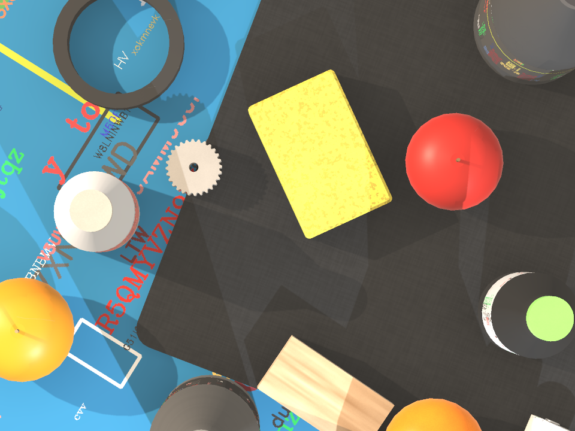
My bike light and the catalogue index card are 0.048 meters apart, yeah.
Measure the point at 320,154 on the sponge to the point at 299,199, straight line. 0.04 meters
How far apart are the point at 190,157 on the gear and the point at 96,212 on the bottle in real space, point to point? 0.12 meters
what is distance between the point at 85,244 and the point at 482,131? 0.3 meters
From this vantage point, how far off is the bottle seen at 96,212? 1.89 meters
